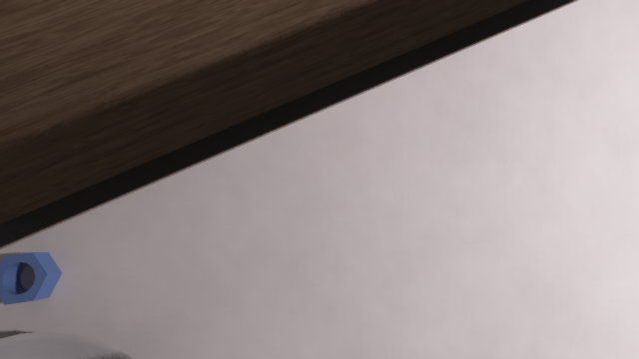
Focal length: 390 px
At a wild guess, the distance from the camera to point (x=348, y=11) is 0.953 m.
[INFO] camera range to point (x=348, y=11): 0.887 m.
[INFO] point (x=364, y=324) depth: 0.284 m.
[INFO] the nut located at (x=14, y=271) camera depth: 0.27 m.
